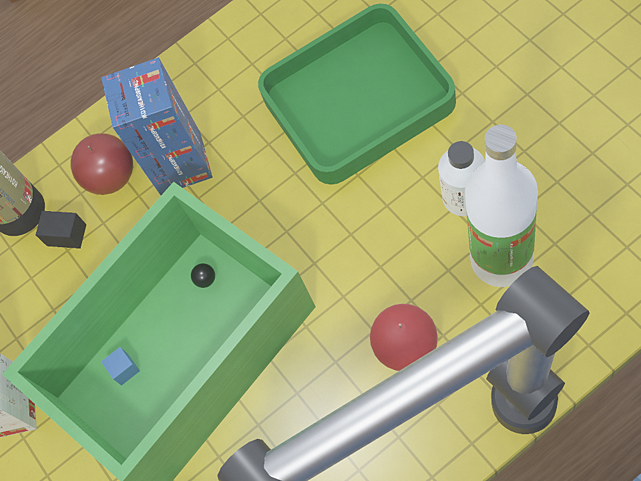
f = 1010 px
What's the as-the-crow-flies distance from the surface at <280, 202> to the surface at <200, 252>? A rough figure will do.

12cm

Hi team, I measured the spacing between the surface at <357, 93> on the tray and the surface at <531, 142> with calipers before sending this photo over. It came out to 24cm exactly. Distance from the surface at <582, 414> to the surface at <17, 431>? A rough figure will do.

121cm

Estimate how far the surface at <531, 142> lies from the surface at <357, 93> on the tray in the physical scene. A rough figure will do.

24cm

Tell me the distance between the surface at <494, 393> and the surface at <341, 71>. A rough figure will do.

50cm

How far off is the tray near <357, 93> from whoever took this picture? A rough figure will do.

136cm

